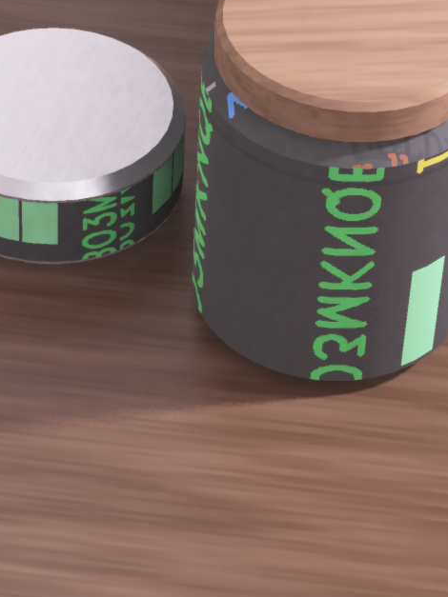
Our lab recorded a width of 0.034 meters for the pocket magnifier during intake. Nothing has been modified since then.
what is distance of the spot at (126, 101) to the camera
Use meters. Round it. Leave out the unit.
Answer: 0.83
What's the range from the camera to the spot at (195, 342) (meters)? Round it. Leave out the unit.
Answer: 0.81
